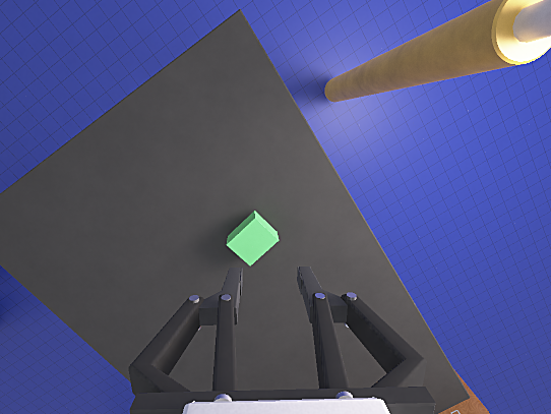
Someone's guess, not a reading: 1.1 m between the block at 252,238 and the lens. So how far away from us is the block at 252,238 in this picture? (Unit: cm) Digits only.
38.9

